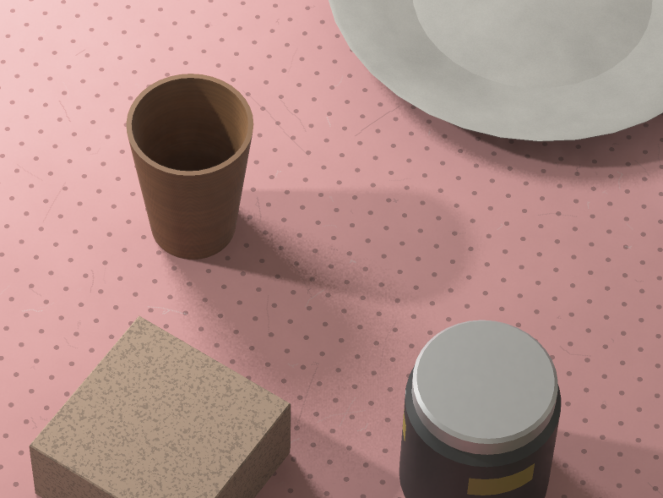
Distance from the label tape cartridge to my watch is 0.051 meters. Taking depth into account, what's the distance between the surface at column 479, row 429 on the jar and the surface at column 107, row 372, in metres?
0.21 meters
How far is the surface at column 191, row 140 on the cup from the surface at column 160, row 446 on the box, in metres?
0.21 meters
